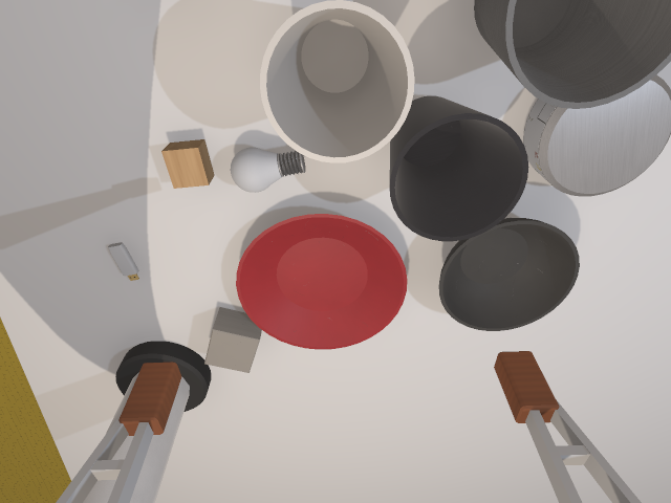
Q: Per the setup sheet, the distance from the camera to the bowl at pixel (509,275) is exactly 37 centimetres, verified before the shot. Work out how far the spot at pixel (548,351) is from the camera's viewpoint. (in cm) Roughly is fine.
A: 43
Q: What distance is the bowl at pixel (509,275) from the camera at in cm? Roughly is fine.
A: 37
